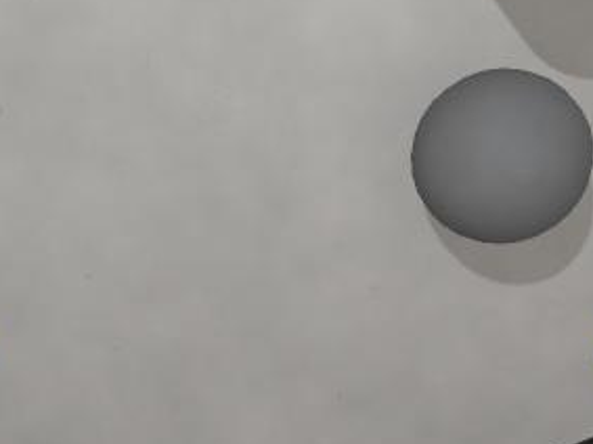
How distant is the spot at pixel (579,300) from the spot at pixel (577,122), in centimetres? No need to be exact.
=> 11 centimetres
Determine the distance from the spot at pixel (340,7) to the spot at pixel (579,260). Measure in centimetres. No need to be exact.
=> 16 centimetres
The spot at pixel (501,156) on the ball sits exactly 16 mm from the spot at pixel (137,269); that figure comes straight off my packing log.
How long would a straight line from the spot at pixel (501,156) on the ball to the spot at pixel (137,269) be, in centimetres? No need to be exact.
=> About 16 centimetres, going by the photo. Is 16 mm a typo?
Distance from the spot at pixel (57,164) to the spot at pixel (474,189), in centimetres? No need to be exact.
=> 17 centimetres
